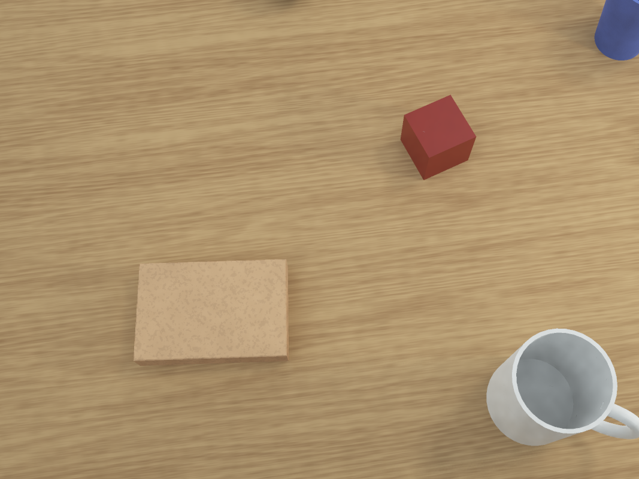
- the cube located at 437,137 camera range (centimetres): 65
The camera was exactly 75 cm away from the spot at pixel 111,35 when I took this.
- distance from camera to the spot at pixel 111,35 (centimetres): 75
